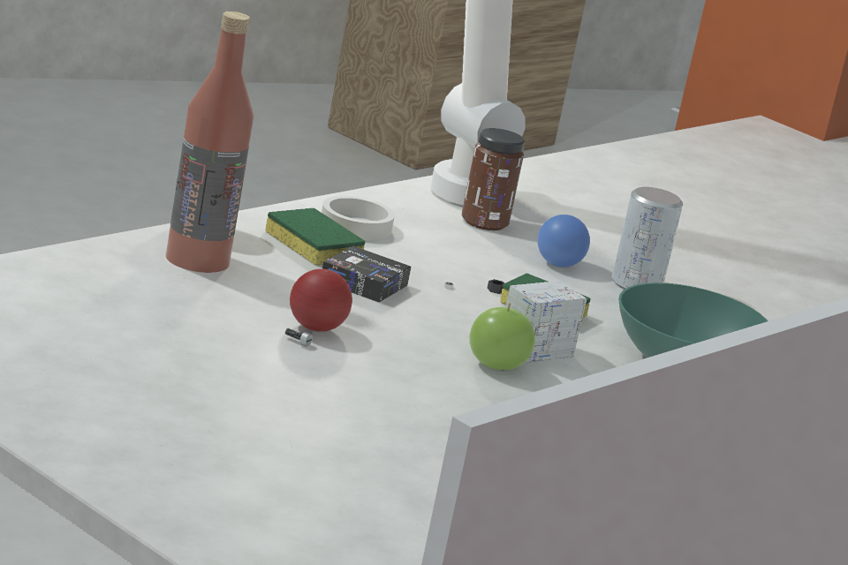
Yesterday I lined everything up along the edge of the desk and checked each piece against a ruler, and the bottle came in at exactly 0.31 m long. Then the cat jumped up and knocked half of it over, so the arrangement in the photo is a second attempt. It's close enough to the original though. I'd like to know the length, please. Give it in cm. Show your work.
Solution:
Actual span = 31.0 cm (as stated)
So the length is 31.0 cm.
